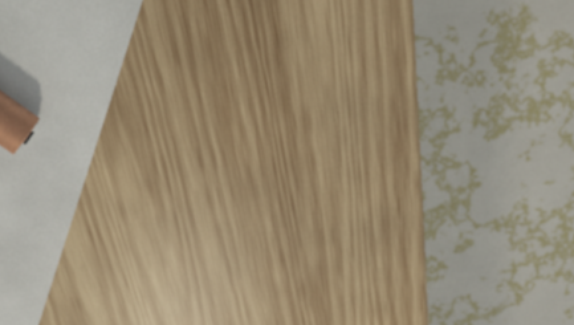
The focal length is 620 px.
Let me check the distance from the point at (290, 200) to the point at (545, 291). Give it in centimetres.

around 131.7 cm

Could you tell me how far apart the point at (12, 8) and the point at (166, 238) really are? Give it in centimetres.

around 11.8 cm

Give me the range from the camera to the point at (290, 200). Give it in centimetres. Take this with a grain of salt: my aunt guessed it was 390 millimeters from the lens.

around 27.5 cm

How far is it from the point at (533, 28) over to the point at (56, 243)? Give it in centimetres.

around 108.3 cm

